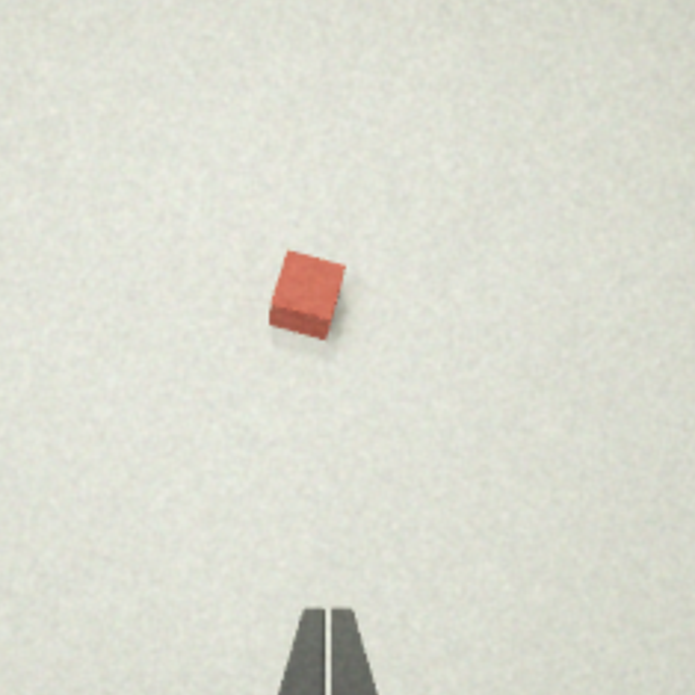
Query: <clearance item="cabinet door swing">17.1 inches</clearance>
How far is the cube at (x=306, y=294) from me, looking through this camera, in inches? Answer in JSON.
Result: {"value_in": 15.8}
